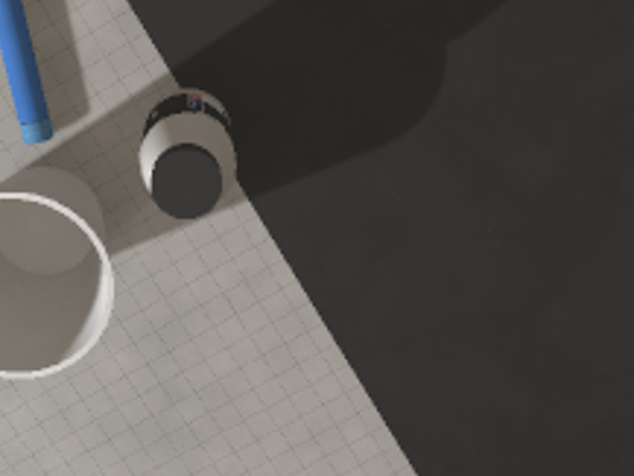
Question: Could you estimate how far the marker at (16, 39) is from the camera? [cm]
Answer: About 50.3 cm

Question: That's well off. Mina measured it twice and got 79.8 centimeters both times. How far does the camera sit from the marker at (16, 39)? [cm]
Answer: 79.8 cm

